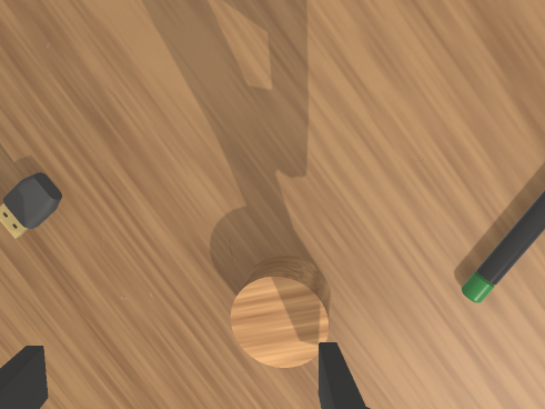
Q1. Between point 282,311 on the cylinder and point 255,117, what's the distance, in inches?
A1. Roughly 2.8 inches

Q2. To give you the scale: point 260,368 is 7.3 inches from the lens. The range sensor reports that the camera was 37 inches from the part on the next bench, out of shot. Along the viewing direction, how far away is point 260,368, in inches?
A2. 7.3 inches

